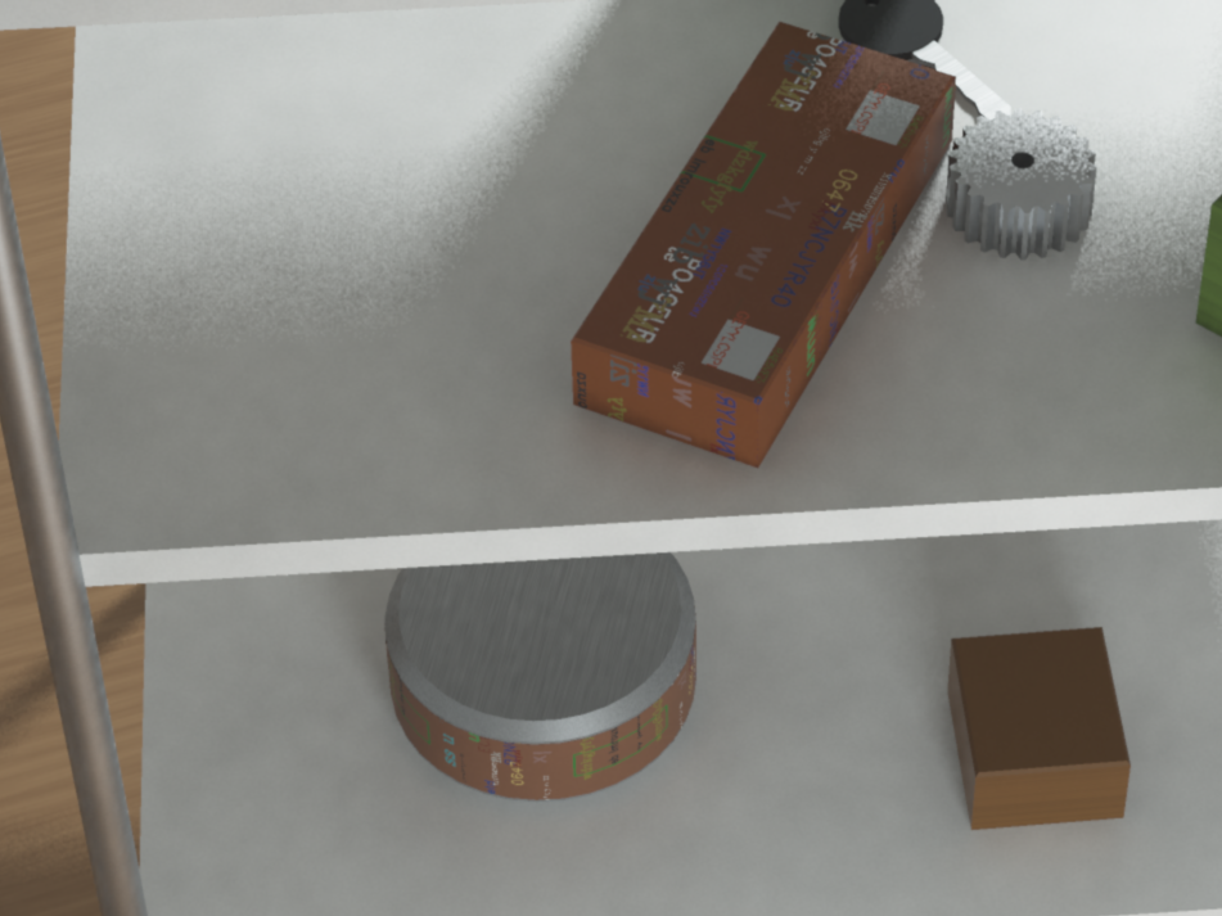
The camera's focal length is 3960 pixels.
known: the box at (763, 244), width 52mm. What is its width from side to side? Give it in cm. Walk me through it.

Physical size ≈ 5.2 cm (as stated)
So the width is 5.2 cm.
